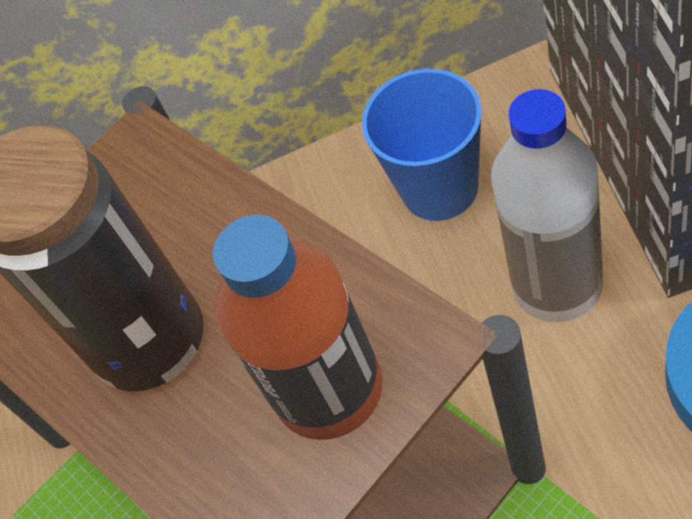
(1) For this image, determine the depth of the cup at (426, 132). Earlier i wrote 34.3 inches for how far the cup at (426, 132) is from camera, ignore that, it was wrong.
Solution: 31.6 inches
